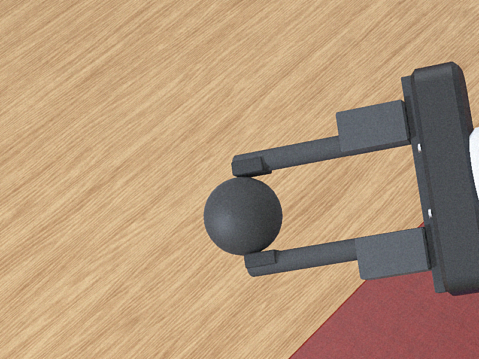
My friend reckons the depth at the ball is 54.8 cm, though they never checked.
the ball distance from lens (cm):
65.9
